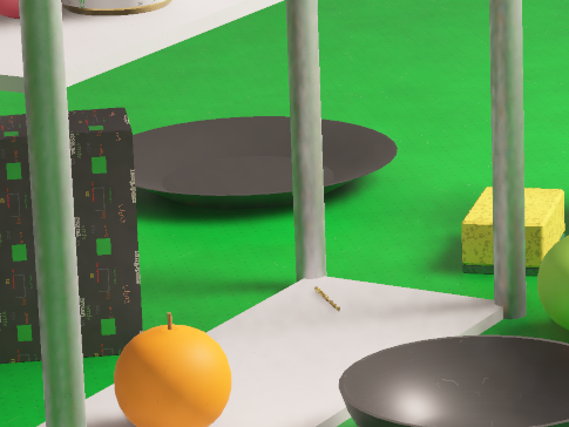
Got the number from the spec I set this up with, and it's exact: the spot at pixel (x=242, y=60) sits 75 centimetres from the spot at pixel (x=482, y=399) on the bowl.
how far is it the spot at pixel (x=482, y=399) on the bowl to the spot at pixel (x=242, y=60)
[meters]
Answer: 0.75
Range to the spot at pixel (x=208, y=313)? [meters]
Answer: 1.52
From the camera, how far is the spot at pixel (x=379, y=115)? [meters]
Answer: 1.9
